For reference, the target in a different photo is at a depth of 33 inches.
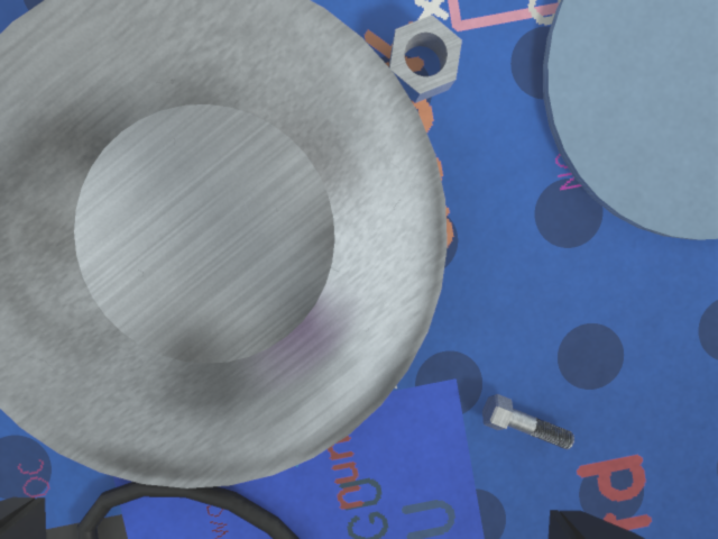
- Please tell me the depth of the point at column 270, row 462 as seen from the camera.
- 5.3 inches.
